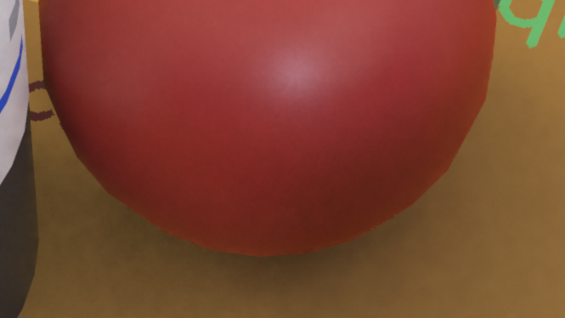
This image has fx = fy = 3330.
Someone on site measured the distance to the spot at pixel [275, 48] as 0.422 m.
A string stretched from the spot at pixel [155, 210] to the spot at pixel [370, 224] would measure 0.029 m.
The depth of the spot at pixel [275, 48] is 0.422 m.
